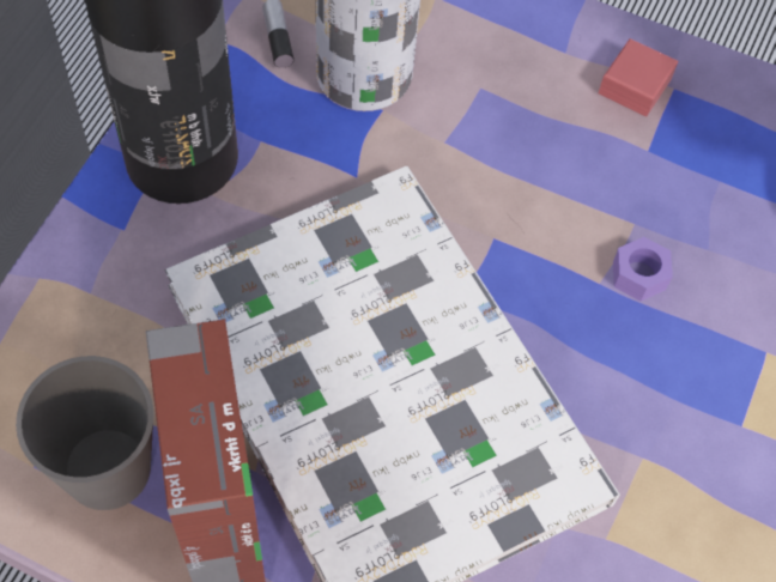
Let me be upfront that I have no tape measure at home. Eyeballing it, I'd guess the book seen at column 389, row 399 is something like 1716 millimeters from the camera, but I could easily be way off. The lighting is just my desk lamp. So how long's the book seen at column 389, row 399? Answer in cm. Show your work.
Distance from the camera ≈ 73.4 cm
Edge pixels: (301, 211), (486, 569)
Size in pixels = √((486 - 301)² + (569 - 211)²) = 403 px
Focal length ≈ 1240 px
True size = distance from the camera · size in pixels / focal length = 73.4 · 403 / 1240 = 23.9 cm
